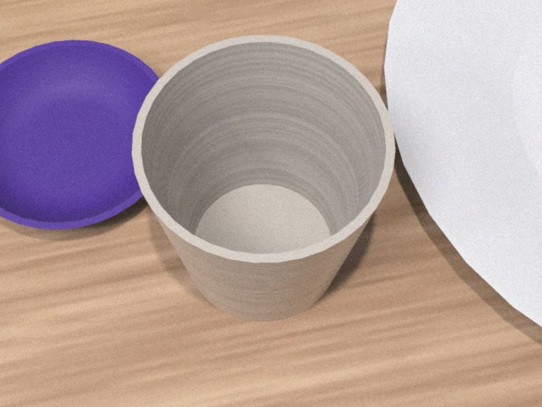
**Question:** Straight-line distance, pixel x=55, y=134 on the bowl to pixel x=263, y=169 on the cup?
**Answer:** 9.1cm

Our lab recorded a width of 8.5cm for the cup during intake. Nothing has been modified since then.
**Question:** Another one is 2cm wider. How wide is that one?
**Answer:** 10.5cm

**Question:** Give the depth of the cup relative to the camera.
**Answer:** 42.6cm

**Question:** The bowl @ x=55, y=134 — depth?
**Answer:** 44.8cm

